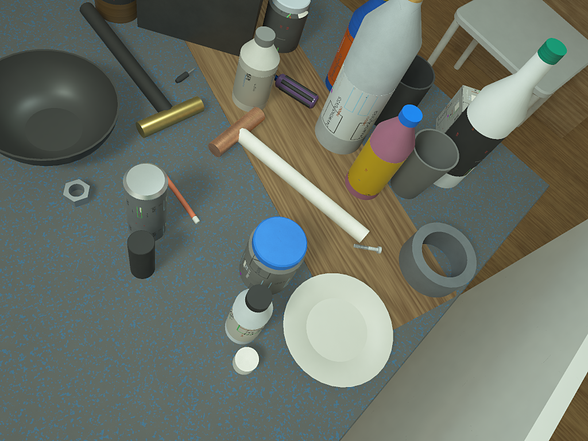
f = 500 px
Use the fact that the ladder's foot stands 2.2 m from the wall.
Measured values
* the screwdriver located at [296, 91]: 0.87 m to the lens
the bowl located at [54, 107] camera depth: 0.77 m
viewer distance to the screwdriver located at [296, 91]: 0.87 m
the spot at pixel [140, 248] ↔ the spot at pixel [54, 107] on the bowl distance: 0.32 m
